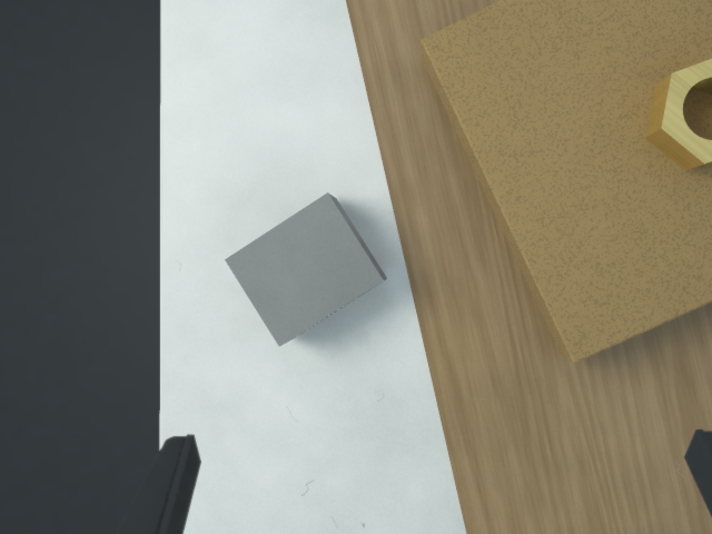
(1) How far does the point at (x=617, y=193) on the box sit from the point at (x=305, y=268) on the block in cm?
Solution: Somewhere around 11.7 cm.
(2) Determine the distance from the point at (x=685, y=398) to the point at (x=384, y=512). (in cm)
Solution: 12.8 cm or so.
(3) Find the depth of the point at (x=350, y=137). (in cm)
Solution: Its depth is about 26.8 cm.
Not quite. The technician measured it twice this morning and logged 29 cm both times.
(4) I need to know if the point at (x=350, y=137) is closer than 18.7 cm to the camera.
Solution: No.
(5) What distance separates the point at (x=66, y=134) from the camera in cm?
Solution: 113.9 cm.
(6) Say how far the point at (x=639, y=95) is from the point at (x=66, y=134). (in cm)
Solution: 108.5 cm
